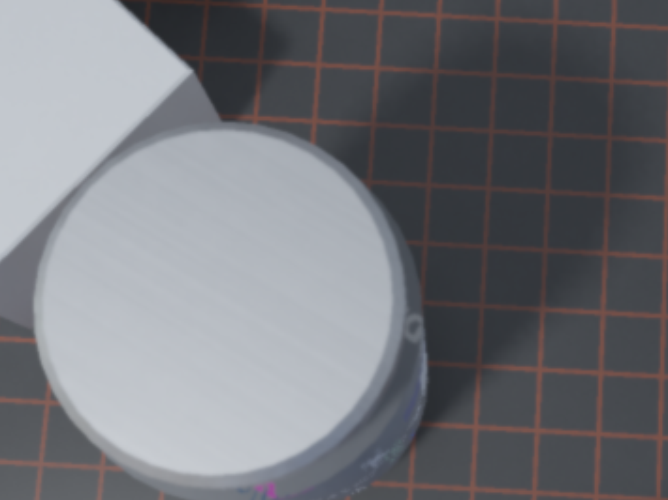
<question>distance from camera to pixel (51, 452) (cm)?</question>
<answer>34.9cm.</answer>
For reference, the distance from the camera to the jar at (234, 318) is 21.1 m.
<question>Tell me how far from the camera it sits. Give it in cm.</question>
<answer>About 21.1cm, going by the photo. Is 21.1 m a typo?</answer>
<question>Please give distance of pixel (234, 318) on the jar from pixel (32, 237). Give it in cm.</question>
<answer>11.4cm.</answer>
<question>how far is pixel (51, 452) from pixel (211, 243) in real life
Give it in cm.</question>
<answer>15.6cm.</answer>
